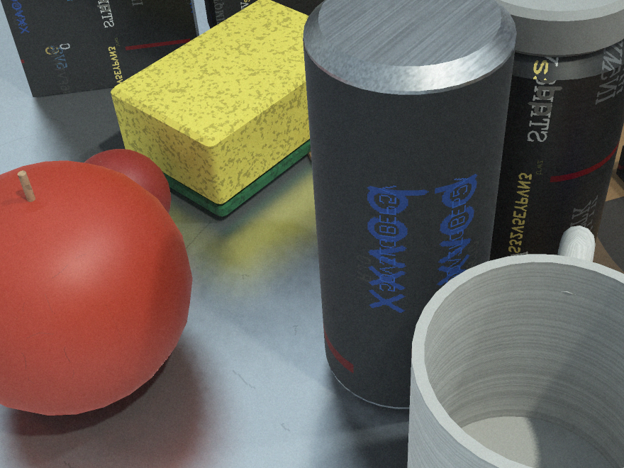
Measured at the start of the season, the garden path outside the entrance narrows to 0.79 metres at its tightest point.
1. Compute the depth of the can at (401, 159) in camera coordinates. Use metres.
0.217
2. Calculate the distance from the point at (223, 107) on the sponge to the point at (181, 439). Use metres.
0.134
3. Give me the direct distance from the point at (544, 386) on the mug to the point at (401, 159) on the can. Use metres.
0.099
